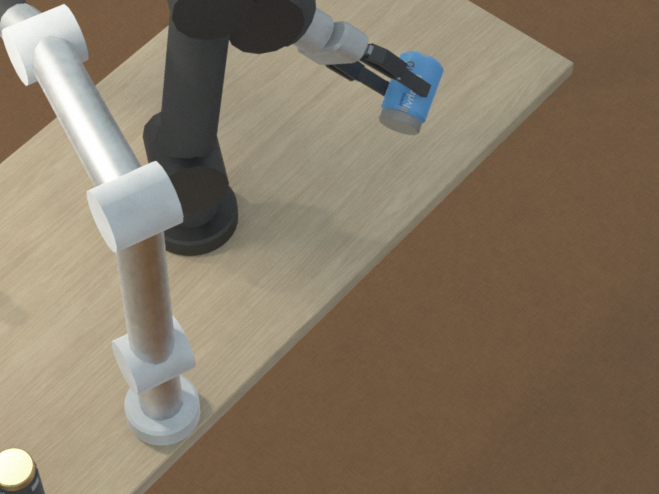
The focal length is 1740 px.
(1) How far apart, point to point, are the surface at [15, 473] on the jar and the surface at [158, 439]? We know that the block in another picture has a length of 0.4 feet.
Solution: Just about 0.8 feet.
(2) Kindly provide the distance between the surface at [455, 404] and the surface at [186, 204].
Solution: Approximately 3.8 feet.
